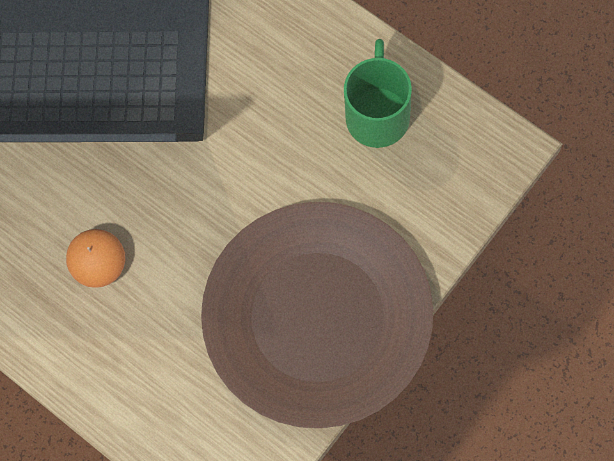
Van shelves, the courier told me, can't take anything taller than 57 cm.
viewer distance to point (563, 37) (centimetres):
231
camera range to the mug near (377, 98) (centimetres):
155
